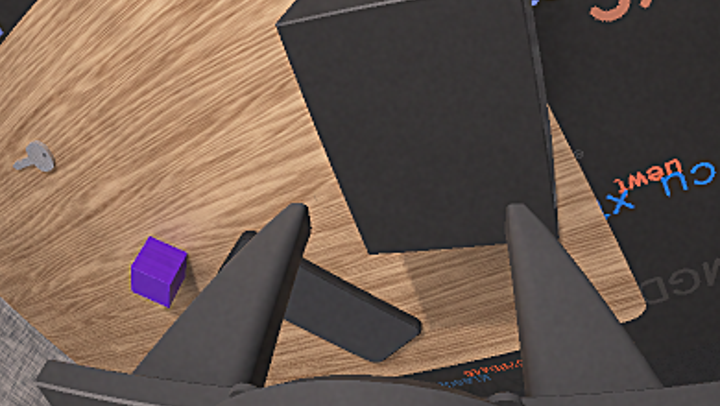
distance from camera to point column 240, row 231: 0.393 meters
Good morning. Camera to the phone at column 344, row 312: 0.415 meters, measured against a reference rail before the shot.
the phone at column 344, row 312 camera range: 0.415 meters
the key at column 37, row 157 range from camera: 0.391 meters
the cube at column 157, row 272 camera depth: 0.403 meters
